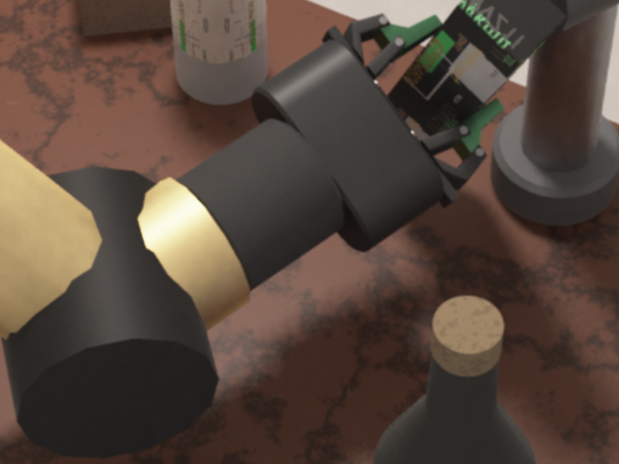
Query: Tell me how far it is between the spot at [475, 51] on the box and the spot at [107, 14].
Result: 0.355 m
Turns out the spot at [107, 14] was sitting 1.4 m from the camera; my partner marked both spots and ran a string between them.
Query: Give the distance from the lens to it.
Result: 1.4 m
